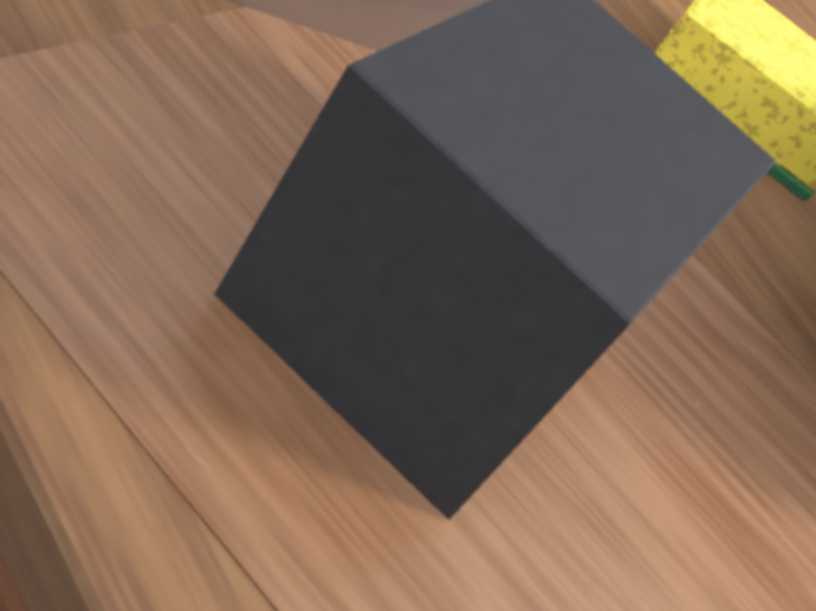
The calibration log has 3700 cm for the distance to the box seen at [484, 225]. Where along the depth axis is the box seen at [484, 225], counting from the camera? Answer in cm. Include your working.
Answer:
3700 cm can't be right, so I'll go by the picture.
Actual span ~ 8.3 cm
Edge pixels: (335, 90), (614, 341)
Span in the image = sqrt((614 - 335)**2 + (341 - 90)**2) = 375 px
Focal length ~ 1220 px
Depth = focal length * actual span / span in the image = 1220 * 8.3 / 375 = 27.0 cm
